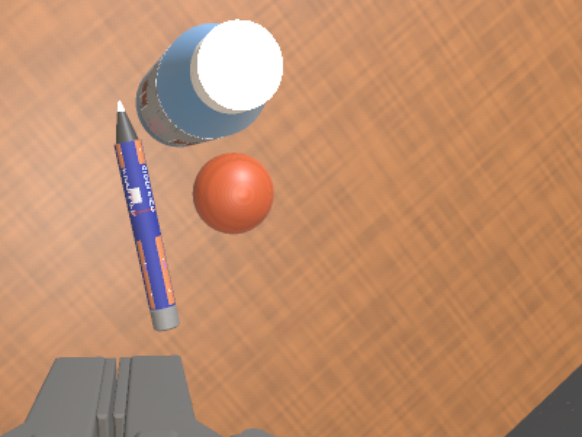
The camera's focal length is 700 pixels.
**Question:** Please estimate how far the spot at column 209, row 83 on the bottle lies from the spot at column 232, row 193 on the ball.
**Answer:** 9.3 cm

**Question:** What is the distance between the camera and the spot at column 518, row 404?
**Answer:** 42.8 cm

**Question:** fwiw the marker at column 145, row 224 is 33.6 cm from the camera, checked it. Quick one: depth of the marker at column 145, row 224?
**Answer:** 33.6 cm

